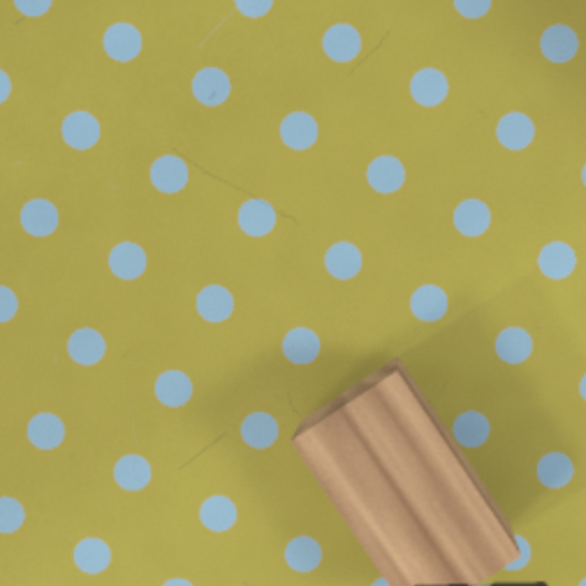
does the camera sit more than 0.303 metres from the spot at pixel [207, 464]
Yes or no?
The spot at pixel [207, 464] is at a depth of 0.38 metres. yes
